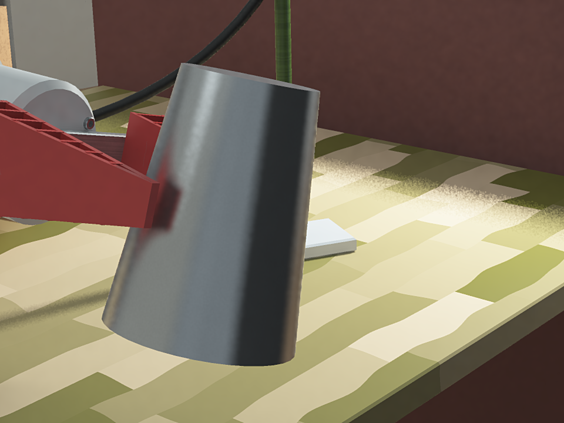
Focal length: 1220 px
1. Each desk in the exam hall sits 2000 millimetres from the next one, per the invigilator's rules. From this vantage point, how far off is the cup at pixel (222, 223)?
379 millimetres.
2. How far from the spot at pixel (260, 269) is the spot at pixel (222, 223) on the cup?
20 millimetres.
